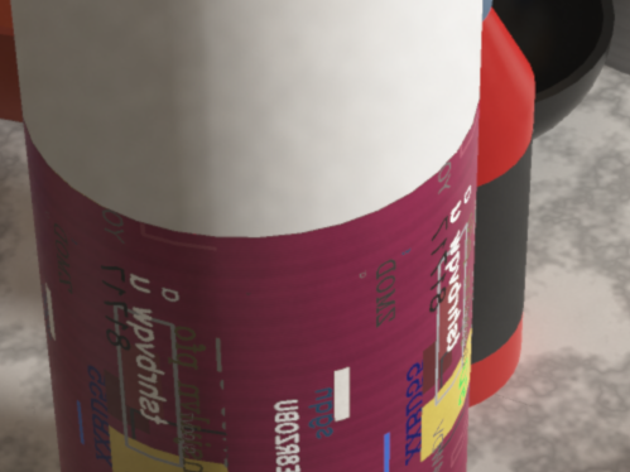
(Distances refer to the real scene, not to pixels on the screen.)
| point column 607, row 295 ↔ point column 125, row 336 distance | 21.5 centimeters |
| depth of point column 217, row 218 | 49.4 centimeters |
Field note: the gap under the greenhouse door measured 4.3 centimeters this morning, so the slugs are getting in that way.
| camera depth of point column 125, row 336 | 52.3 centimeters |
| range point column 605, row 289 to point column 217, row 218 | 23.5 centimeters |
